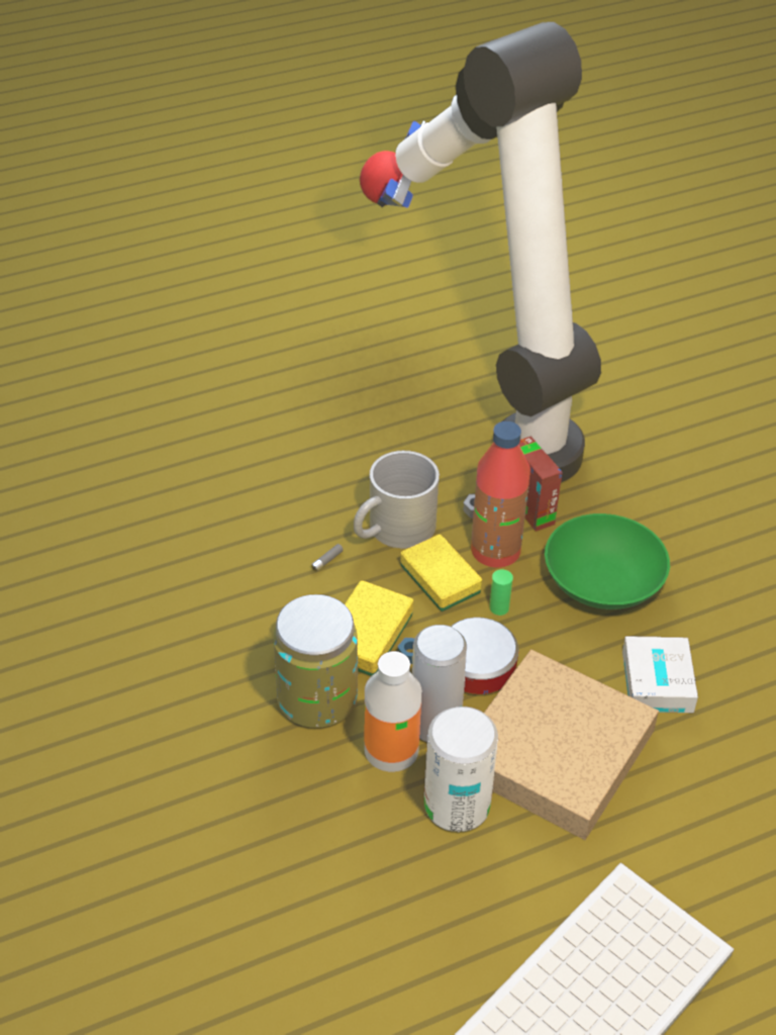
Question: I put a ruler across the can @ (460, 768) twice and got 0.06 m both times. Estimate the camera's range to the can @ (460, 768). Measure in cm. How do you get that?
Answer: Real span ≈ 6.0 cm (from the question)
Edge pixels: (427, 765), (493, 772)
Apparent span = √((493 - 427)² + (772 - 765)²) = 66 px
Focal length ≈ 1470 px
Distance from the camera = focal length × real span / apparent span = 1470 × 6.0 / 66 = 133.6 cm
